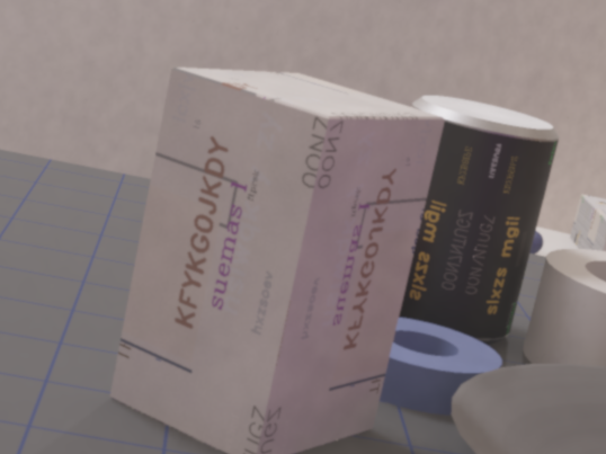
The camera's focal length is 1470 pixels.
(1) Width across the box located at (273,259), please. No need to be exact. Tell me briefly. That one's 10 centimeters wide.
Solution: The physical width of the box located at (273,259) comes out to 10 centimeters.
